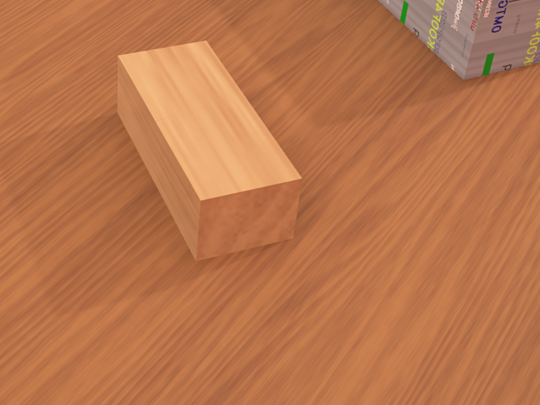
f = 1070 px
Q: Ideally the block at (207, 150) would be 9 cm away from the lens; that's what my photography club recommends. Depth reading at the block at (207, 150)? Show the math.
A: Physical size ≈ 4.1 cm
Edge pixels: (151, 175), (259, 118)
Apparent size = √((259 - 151)² + (175 - 118)²) = 122 px
Depth = focal length · physical size / apparent size = 1070 · 4.1 / 122 = 36.0 cm
